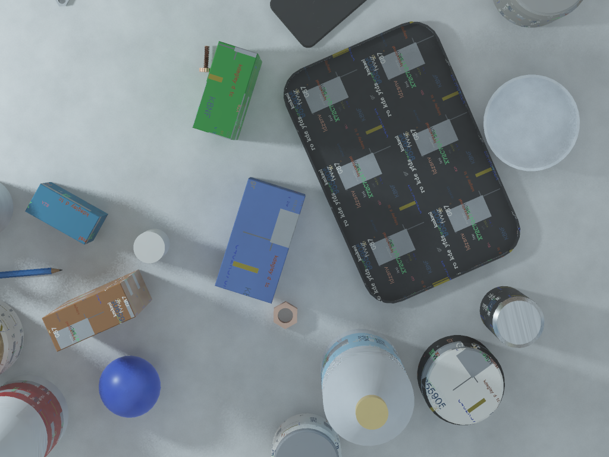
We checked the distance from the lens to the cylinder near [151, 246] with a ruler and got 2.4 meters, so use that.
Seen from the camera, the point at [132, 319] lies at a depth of 2.49 meters.
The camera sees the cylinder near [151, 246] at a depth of 2.4 meters.
